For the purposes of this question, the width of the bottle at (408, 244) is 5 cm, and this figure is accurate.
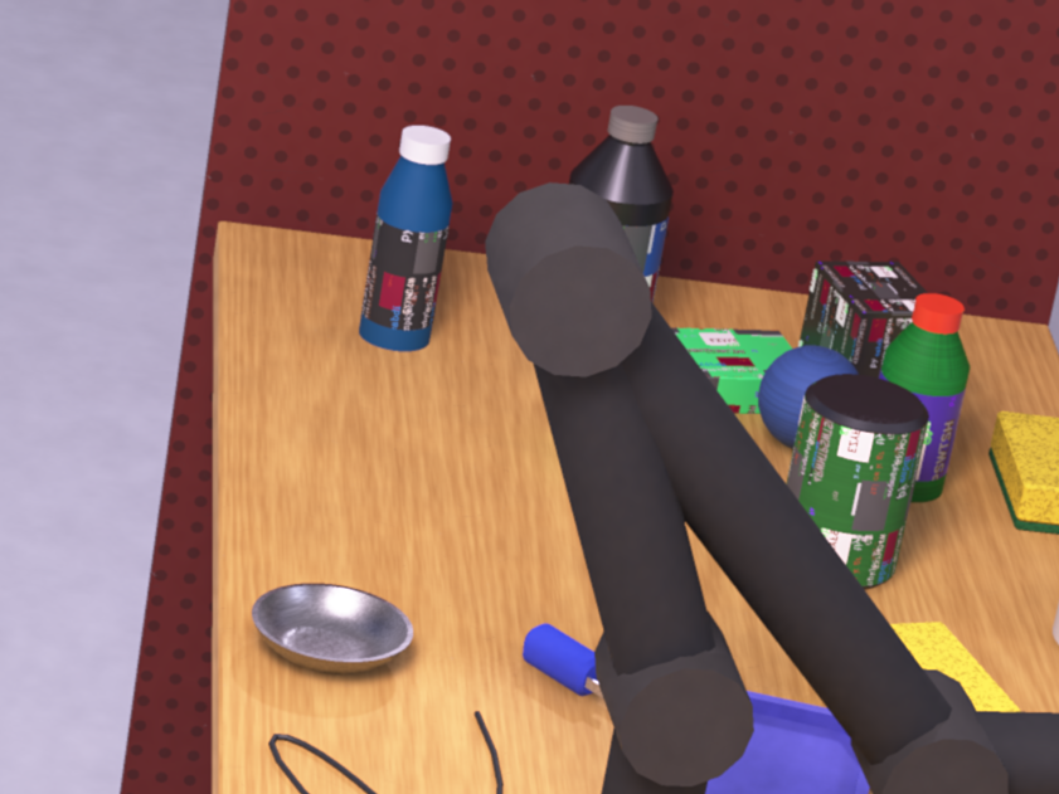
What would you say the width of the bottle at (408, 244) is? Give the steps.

Actual size: about 5.0 cm (as stated)
No estimate is needed, so the answer is 5.0 cm.
